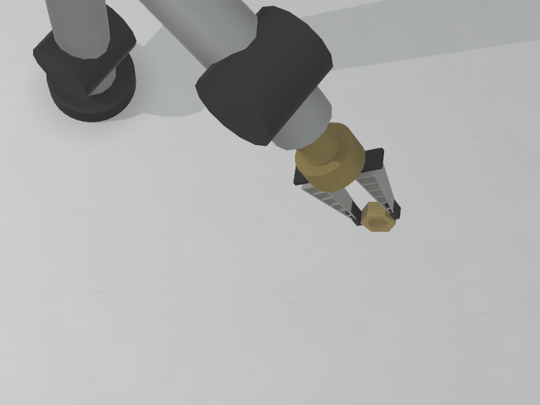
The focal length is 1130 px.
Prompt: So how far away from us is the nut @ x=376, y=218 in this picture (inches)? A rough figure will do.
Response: 46in

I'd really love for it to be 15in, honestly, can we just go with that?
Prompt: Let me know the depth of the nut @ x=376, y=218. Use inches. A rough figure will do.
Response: 46in

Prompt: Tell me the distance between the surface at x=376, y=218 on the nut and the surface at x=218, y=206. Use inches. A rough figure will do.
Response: 12in

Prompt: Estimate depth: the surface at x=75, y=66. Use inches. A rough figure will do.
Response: 52in

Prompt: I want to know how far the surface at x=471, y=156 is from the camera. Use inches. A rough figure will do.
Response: 57in

